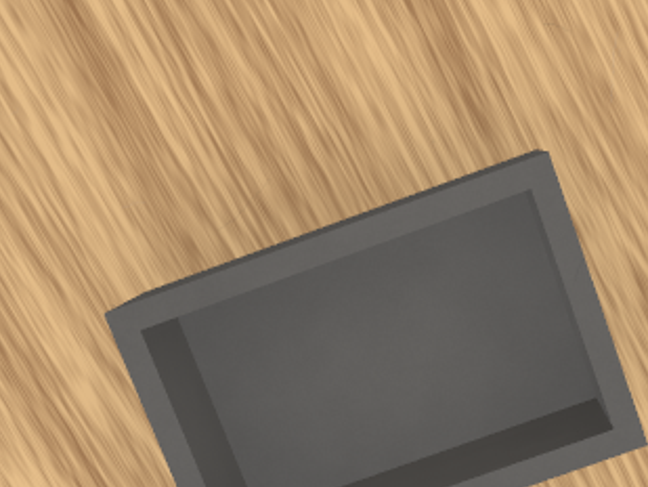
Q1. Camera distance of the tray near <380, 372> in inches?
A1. 11.8 in, roughly.

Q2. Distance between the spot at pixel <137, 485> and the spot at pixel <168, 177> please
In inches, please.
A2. It's about 3.3 in.

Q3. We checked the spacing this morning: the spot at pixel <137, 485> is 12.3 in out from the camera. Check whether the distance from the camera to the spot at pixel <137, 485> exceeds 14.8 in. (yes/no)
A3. No.

